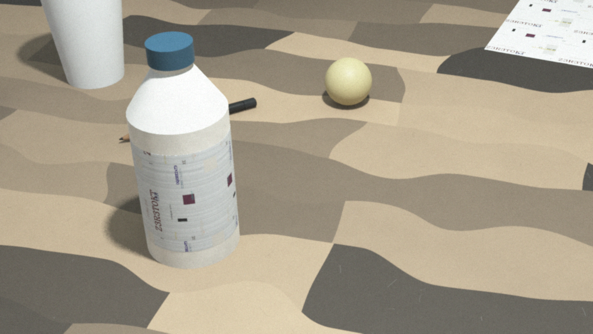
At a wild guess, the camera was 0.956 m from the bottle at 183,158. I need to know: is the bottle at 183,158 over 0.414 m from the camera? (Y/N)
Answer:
Y
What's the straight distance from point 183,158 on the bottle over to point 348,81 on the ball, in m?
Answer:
They're about 0.248 m apart.
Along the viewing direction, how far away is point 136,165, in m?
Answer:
0.553 m from the camera.
